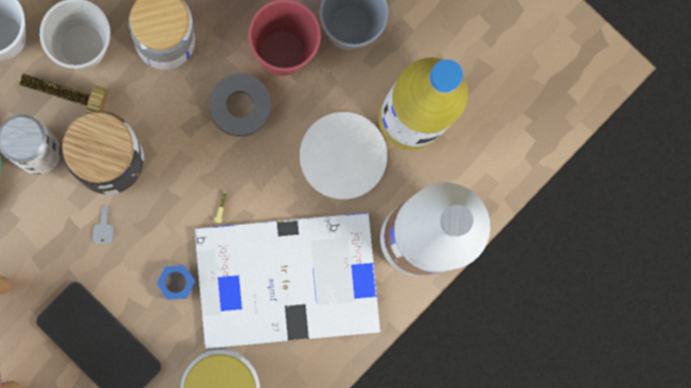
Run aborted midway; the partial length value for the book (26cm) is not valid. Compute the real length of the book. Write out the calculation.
Depth ≈ 166.7 cm
Edge pixels: (201, 288), (373, 272)
Span in the image = √((373 - 201)² + (288 - 272)²) = 173 px
Focal length ≈ 1440 px
Actual span = depth · span in the image / focal length = 166.7 · 173 / 1440 = 20.0 cm
